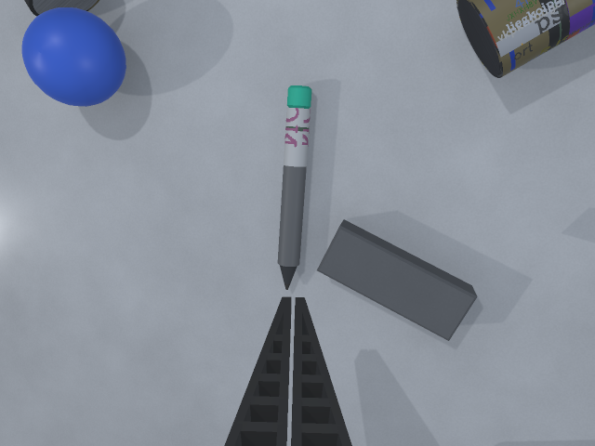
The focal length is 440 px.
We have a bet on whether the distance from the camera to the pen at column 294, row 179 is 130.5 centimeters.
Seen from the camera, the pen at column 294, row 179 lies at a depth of 19 centimeters.
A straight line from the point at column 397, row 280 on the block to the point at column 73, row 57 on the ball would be 15.6 centimeters long.
